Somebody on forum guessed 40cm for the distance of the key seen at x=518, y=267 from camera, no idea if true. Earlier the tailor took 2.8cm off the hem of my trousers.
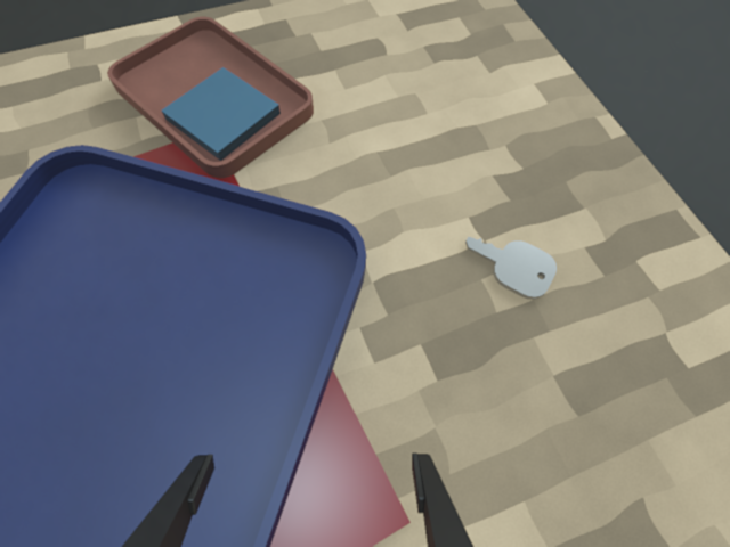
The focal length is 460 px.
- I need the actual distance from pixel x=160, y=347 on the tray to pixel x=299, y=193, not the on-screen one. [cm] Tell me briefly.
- About 10.4cm, straight-line.
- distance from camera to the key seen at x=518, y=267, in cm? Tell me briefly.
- 22.7cm.
